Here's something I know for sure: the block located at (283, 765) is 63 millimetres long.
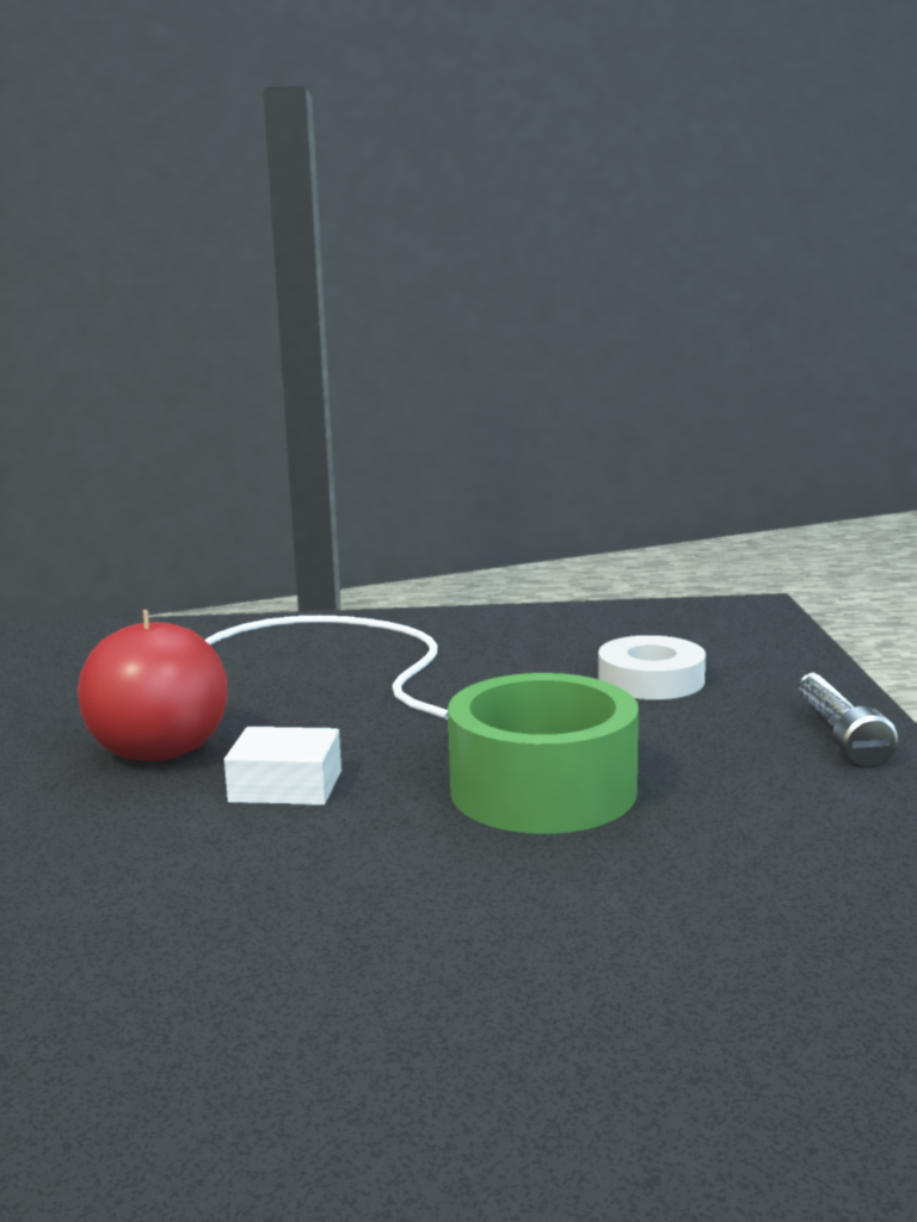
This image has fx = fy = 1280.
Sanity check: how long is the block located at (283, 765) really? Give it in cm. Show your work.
Real size ≈ 6.3 cm (given)
Answer: 6.3 cm
